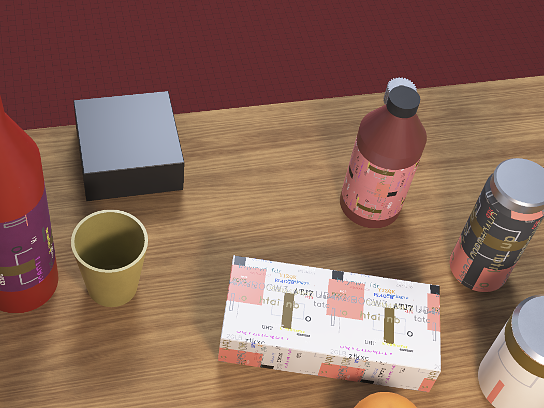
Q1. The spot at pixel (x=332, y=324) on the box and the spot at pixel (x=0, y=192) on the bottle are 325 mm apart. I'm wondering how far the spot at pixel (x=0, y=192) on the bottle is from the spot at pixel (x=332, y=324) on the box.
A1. 325 mm

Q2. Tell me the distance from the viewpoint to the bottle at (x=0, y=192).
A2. 716 mm

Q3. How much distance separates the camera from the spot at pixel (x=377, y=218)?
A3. 958 mm

